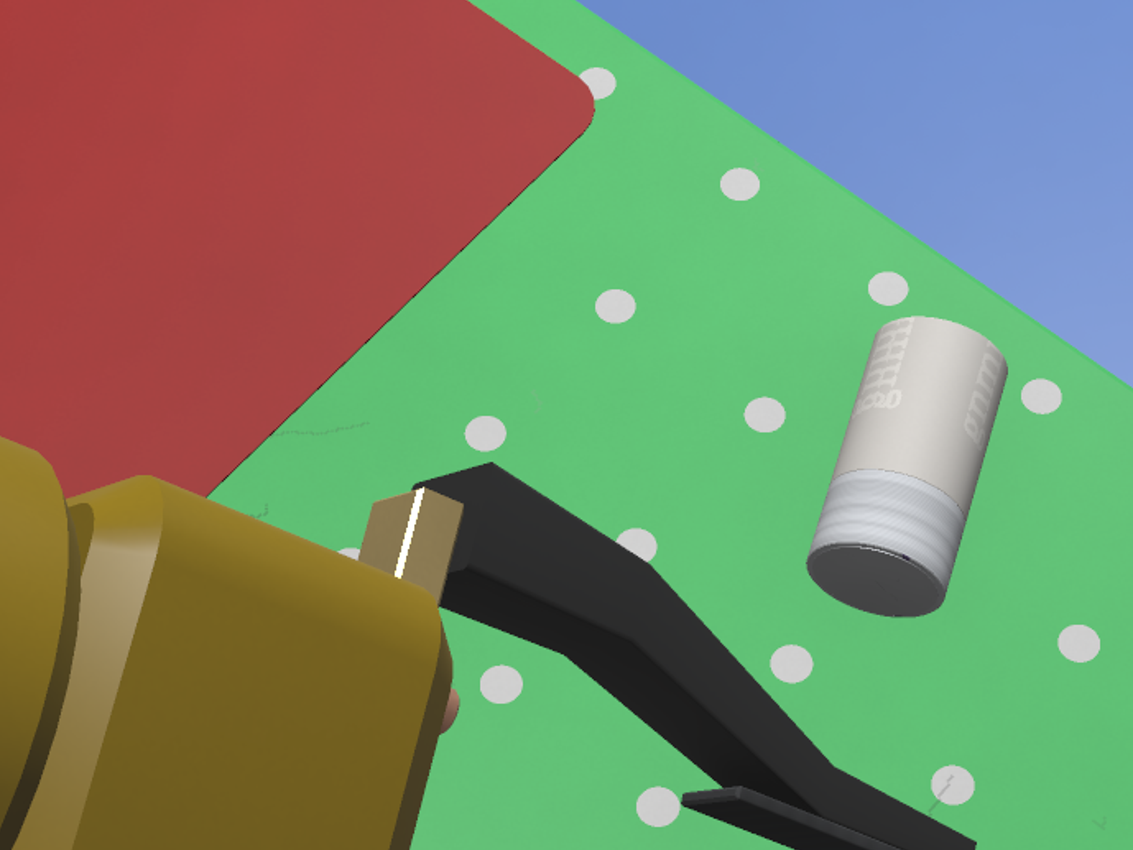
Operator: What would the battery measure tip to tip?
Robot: 5.6 centimetres
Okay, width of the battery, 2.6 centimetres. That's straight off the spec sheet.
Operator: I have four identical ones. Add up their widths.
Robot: 10.4 centimetres
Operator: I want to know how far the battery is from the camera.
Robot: 60.6 centimetres
